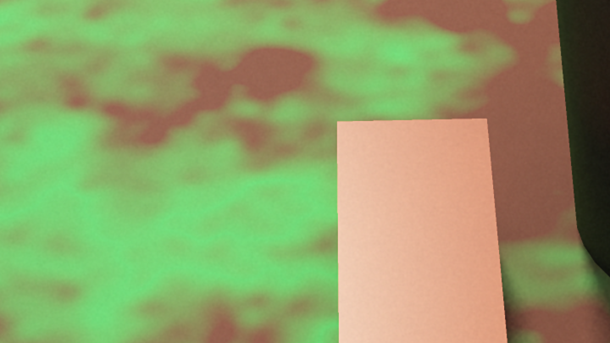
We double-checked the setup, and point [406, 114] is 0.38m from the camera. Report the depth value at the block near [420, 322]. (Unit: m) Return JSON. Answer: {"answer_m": 0.311}
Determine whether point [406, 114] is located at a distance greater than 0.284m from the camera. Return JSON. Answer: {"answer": true}
